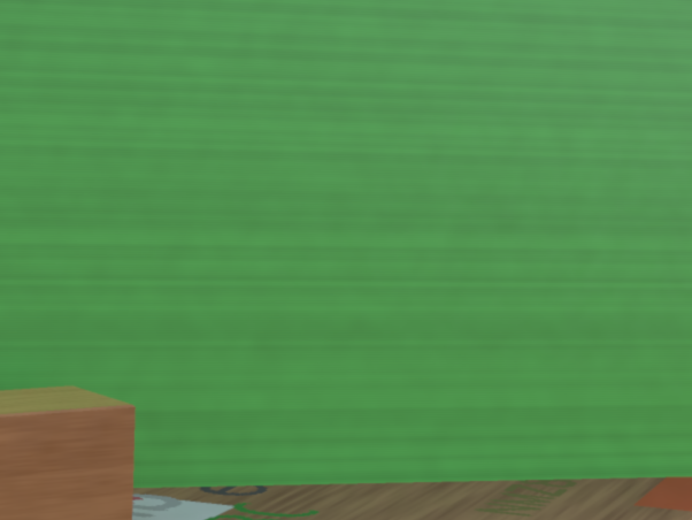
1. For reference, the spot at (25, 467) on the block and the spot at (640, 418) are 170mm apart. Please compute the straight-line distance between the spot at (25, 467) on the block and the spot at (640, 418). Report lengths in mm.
The straight-line distance between the spot at (25, 467) on the block and the spot at (640, 418) is 170mm.
